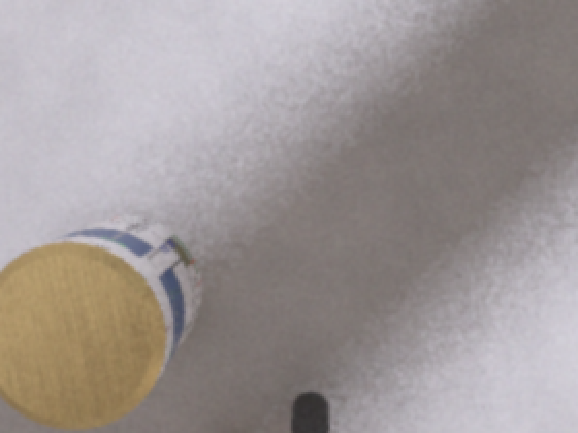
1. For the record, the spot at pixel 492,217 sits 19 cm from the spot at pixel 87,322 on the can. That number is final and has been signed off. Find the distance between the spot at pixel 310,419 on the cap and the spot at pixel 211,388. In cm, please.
about 5.2 cm
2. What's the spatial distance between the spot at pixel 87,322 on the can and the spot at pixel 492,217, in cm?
19 cm
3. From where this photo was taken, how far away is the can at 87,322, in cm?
about 33.4 cm
